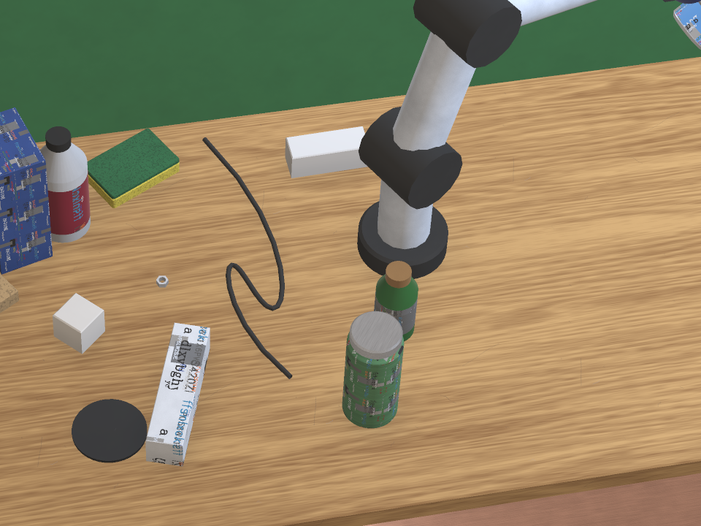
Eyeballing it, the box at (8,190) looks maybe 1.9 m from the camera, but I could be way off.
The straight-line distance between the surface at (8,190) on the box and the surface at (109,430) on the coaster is 0.3 m.
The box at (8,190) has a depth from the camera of 2.93 m.
